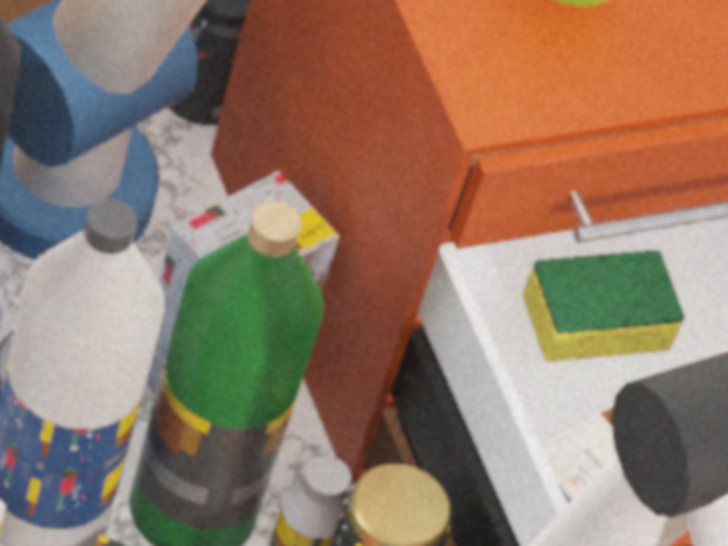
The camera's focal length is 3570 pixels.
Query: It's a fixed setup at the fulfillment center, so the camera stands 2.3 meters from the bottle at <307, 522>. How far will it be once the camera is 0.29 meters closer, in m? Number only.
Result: 2.01
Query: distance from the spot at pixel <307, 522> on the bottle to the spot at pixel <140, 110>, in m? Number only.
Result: 0.31
